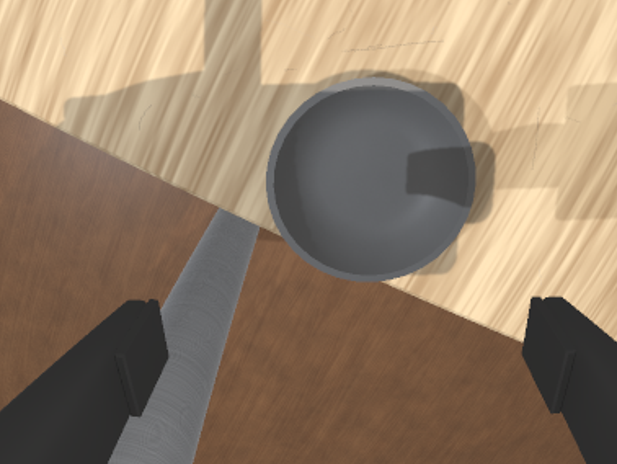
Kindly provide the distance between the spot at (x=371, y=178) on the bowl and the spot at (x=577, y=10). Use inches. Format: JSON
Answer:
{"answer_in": 4.6}
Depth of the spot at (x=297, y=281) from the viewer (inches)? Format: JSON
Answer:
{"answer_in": 43.3}
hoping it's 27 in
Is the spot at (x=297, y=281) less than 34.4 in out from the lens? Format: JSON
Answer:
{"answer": false}
